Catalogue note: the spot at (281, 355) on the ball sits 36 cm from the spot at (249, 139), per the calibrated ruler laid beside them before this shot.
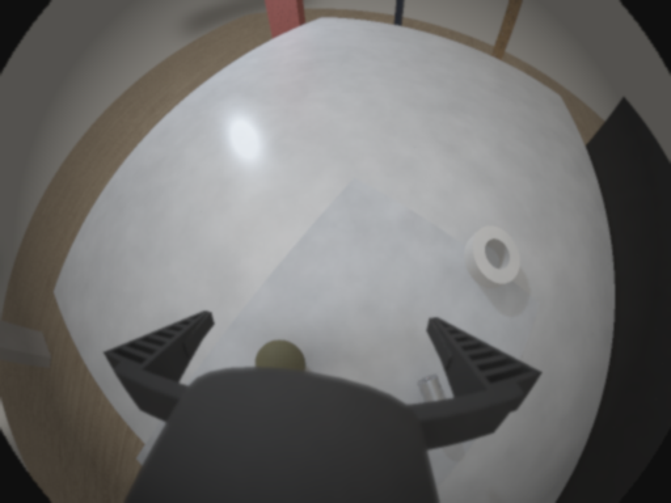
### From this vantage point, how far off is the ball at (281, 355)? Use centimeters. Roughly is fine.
20

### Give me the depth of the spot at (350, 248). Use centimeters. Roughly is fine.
29

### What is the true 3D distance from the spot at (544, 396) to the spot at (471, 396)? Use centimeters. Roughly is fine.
32

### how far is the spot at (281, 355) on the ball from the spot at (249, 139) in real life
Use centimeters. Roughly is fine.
36

